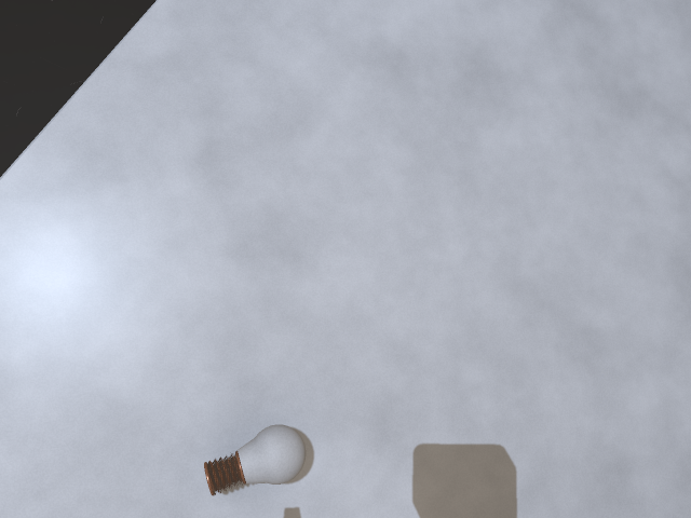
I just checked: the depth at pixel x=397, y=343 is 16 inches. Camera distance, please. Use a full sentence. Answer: The camera sees pixel x=397, y=343 at a depth of 16 inches.
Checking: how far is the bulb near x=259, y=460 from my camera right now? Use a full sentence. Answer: Along the camera's viewing axis, the bulb near x=259, y=460 is 13.3 inches out.
